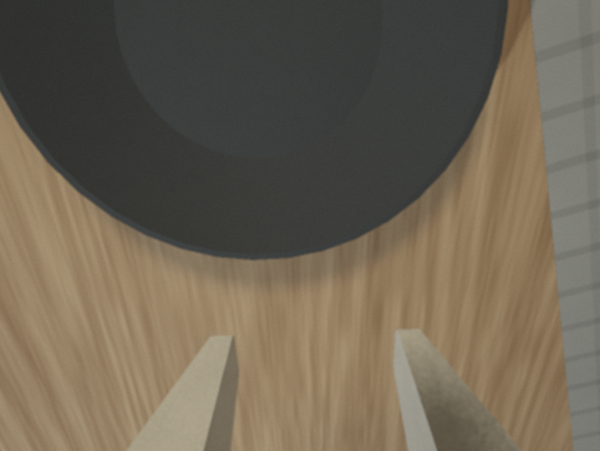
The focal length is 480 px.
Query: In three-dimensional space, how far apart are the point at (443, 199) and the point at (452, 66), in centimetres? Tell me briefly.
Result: Looks like 6.4 cm.
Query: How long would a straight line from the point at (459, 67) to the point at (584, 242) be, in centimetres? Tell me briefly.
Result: Estimated: 11.5 cm.
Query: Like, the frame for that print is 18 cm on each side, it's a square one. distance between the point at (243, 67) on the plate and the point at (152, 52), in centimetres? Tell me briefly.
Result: Around 3.3 cm, point to point.
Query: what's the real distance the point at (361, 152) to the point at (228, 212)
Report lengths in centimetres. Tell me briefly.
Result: Approximately 5.9 cm.
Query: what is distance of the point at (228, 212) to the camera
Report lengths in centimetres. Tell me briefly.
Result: I'd estimate 19.5 cm.
